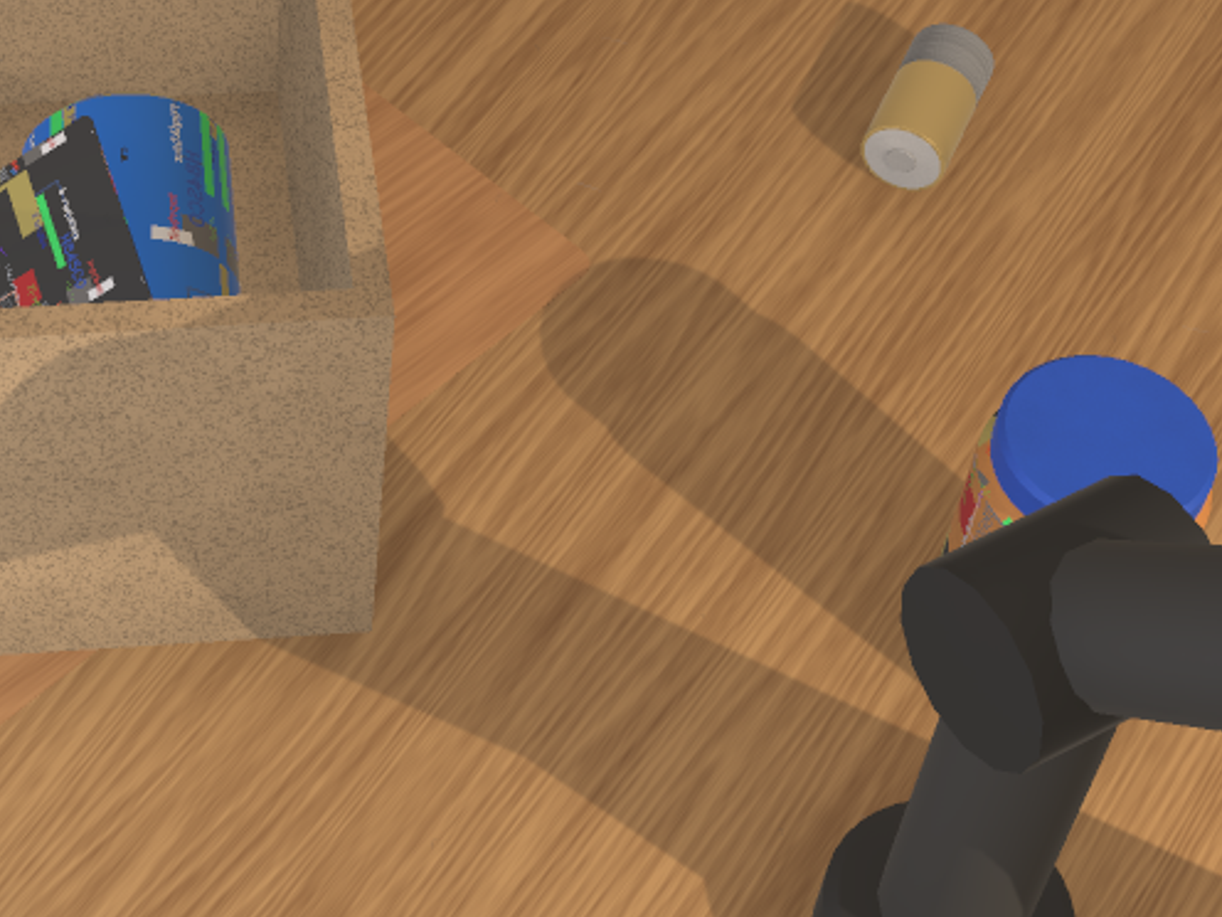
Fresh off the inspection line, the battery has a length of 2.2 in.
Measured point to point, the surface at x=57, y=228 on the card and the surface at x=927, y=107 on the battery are 11.4 in apart.
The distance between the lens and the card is 30.7 in.
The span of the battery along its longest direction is 2.2 in.
